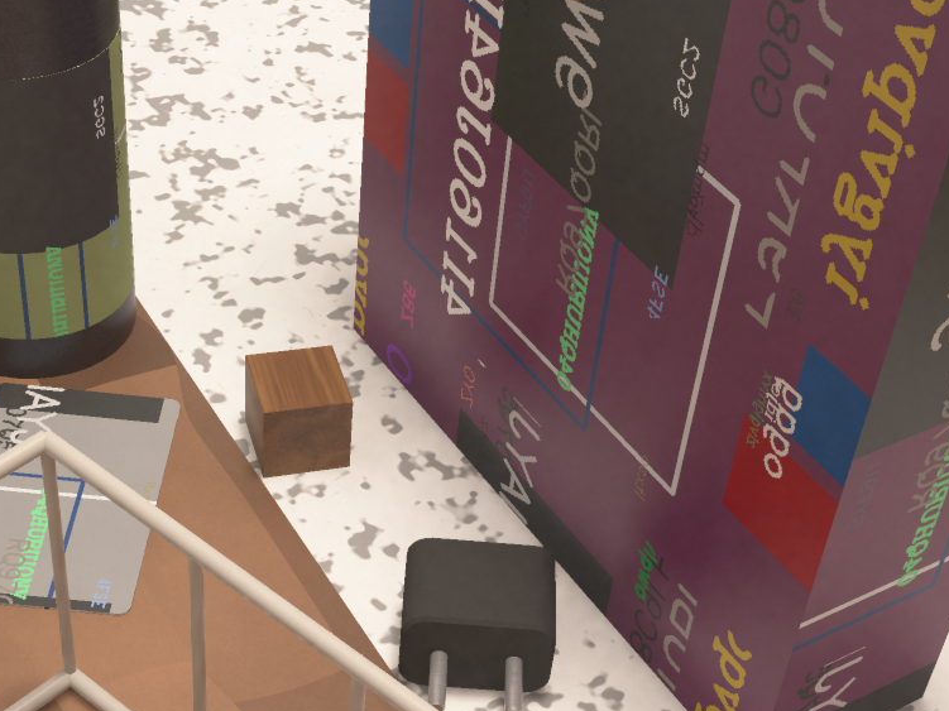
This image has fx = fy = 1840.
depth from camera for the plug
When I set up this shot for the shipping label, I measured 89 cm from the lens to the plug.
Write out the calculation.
Depth ≈ 89.0 cm (as stated)
There's nothing to calculate: the depth is 89.0 cm.
